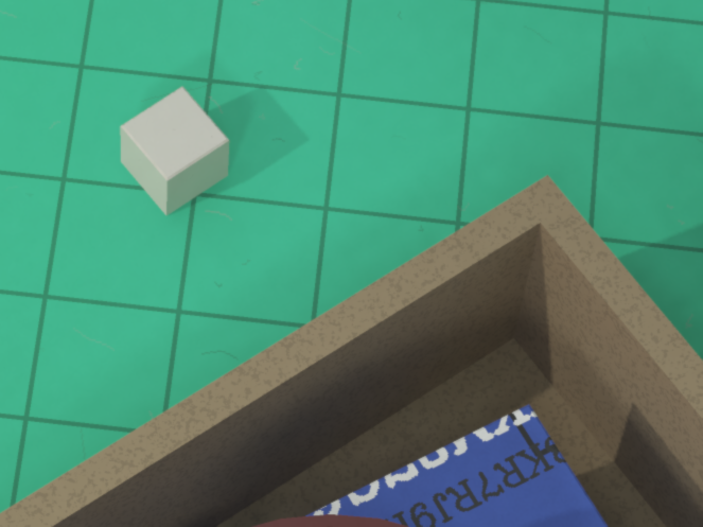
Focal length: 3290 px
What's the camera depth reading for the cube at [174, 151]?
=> 960 millimetres.
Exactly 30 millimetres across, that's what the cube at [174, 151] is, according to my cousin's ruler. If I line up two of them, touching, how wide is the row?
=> 60 millimetres.
